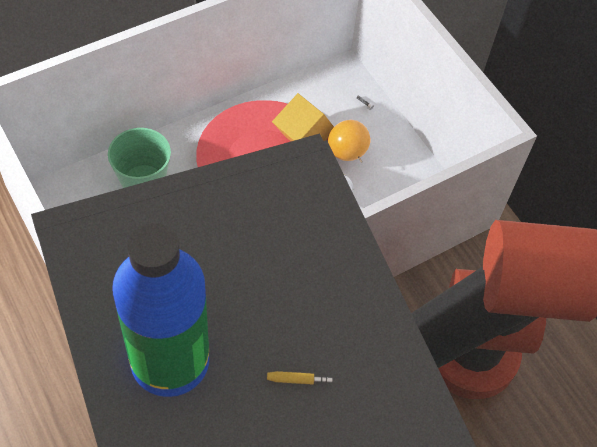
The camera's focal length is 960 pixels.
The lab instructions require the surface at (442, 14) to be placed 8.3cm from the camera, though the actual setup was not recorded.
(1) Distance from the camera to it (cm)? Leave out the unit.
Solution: 245.3
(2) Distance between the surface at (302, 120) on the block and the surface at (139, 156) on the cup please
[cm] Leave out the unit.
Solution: 24.5
